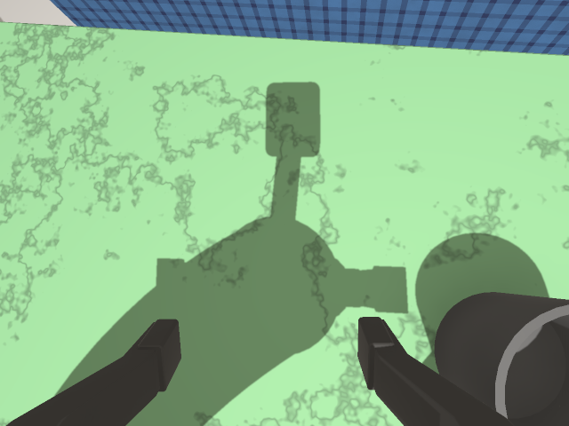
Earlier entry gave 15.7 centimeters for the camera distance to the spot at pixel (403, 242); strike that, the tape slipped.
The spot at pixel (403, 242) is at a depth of 21 centimeters.
